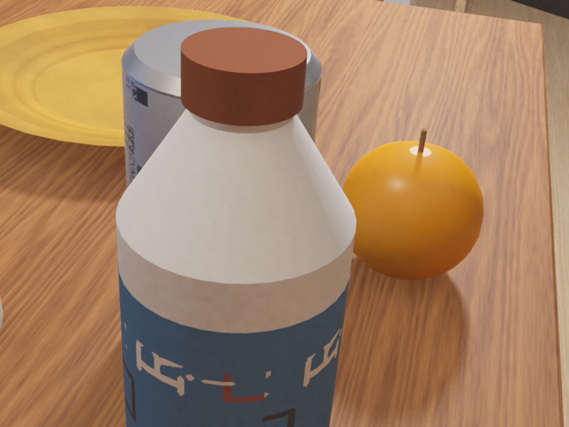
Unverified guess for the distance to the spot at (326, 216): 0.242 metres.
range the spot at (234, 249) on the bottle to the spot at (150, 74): 0.083 metres
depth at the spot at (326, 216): 0.202 metres
